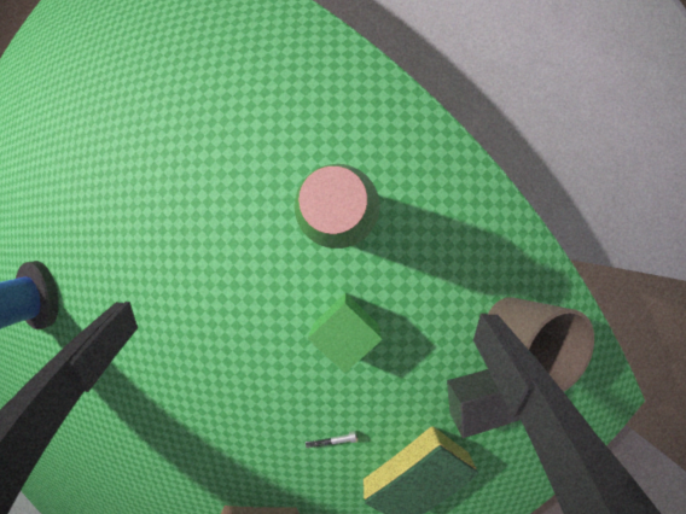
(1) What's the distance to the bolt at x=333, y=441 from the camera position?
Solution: 29.1 cm
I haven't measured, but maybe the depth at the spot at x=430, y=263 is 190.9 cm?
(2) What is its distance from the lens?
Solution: 28.2 cm
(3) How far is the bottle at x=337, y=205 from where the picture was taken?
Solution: 14.2 cm
